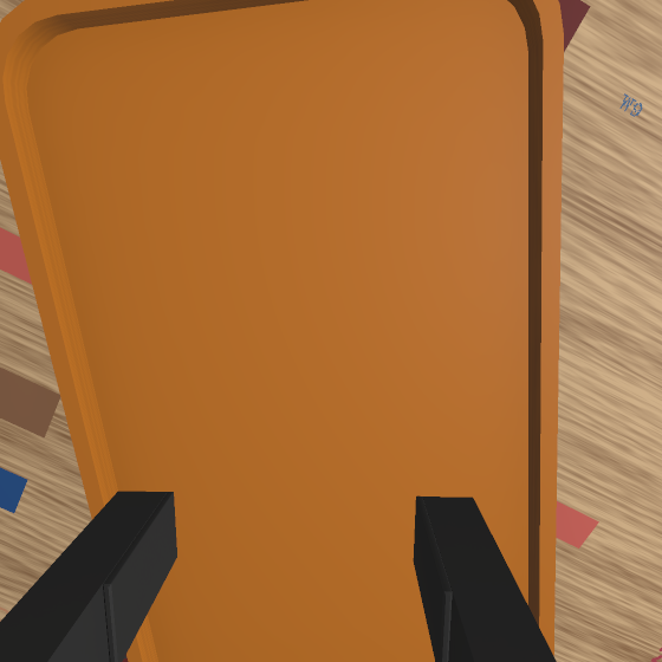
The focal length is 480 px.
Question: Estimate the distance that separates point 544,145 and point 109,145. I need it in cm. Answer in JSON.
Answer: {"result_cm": 14.6}

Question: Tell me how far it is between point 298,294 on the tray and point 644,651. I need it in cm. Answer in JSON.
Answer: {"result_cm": 22.7}

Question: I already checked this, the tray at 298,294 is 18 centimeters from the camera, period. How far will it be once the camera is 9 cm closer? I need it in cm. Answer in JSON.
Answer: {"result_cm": 9}

